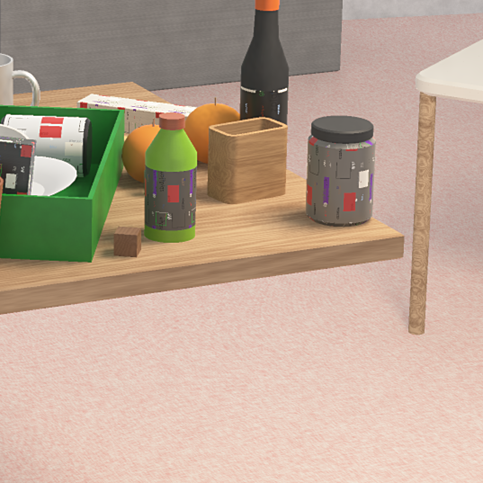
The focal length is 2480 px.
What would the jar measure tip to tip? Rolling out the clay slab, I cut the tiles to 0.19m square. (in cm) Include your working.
Depth ≈ 292.3 cm
Edge pixels: (338, 226), (342, 115)
Size in pixels = √((342 − 338)² + (226 − 115)²) = 111 px
True size = depth × size in pixels ÷ focal length = 292.3 × 111 ÷ 2480 = 13.1 cm
